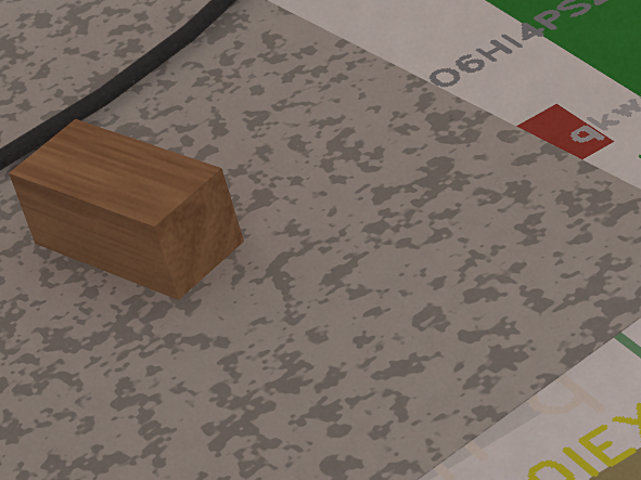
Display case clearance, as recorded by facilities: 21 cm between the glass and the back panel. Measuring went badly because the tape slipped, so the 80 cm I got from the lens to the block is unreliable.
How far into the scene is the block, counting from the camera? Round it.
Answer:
57 cm
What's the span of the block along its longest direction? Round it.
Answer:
6 cm
